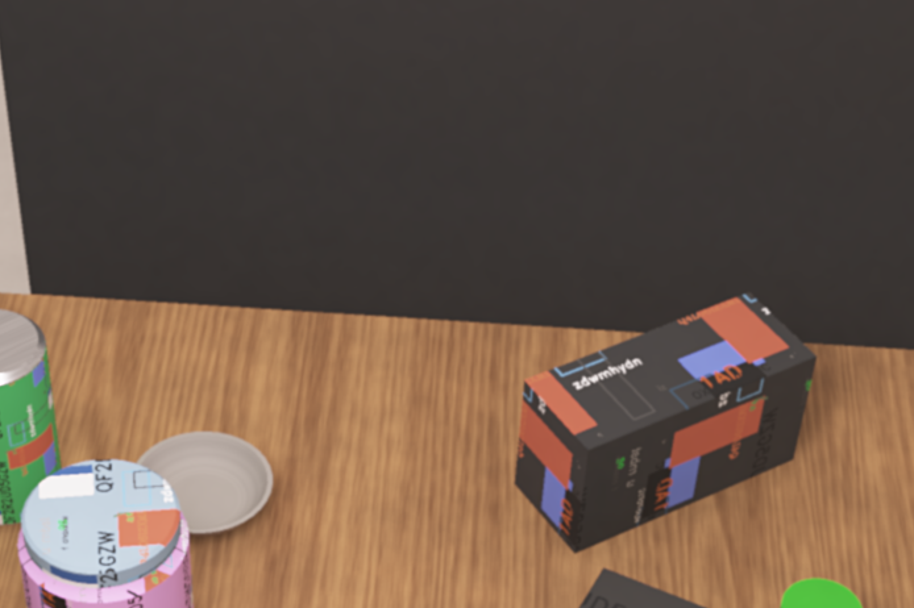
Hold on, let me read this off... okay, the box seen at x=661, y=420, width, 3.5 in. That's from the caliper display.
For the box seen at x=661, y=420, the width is 3.5 in.
